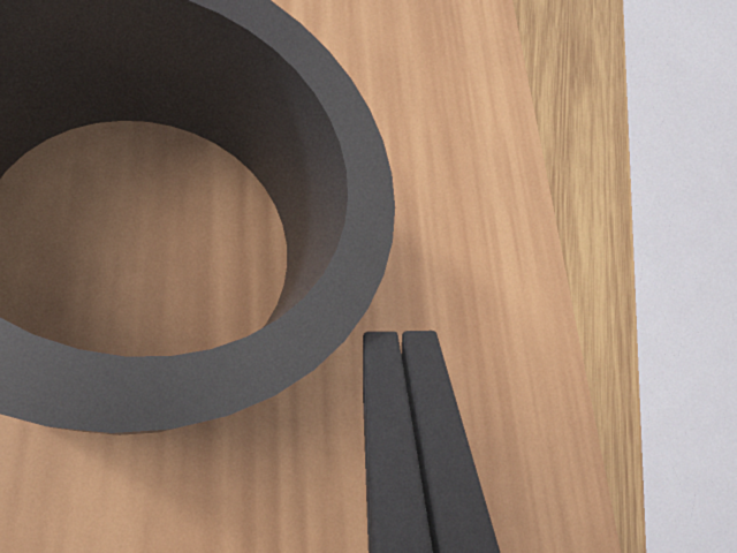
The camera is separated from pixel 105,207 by 0.128 m.
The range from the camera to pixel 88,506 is 0.108 m.
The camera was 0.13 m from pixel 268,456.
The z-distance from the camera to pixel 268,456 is 0.13 m.
